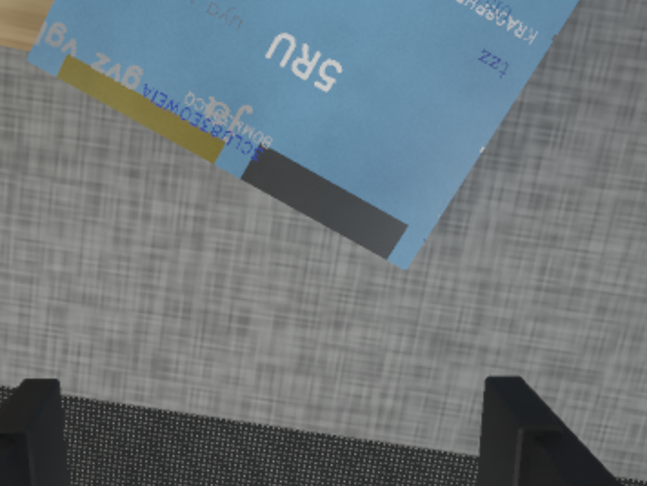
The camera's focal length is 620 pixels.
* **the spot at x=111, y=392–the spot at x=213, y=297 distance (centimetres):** 5.4
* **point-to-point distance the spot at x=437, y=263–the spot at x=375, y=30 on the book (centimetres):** 8.7
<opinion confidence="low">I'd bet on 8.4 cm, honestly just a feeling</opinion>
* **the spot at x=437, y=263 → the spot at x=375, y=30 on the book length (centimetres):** 8.7
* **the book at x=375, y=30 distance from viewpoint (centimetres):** 17.4
